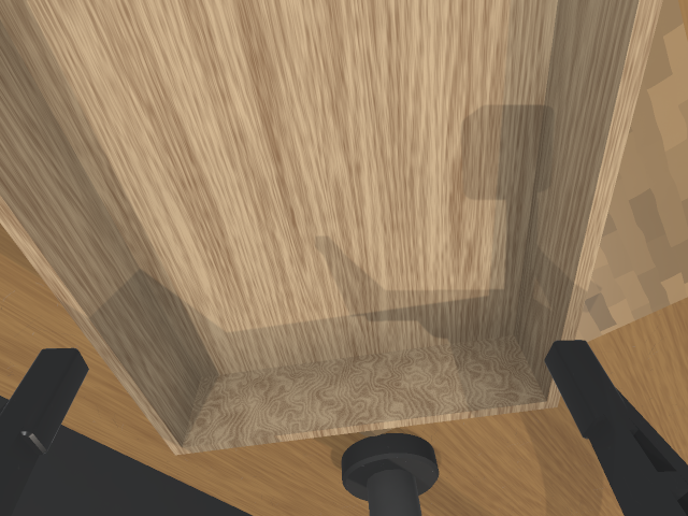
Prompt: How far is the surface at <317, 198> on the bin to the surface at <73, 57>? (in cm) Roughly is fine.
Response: I'd say 13 centimetres.

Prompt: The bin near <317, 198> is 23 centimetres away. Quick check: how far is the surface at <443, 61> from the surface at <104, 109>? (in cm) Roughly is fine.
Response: I get 16 centimetres.

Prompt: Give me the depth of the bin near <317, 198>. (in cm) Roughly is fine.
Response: From what you told me, 23 centimetres.

